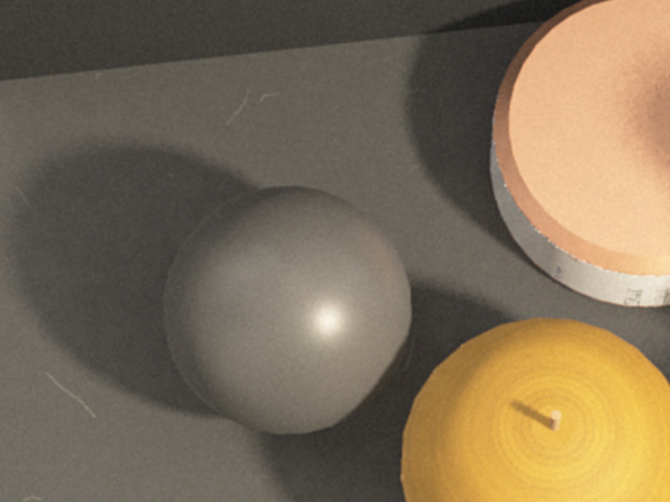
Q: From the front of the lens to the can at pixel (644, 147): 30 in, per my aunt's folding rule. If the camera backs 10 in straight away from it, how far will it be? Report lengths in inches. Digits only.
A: 40
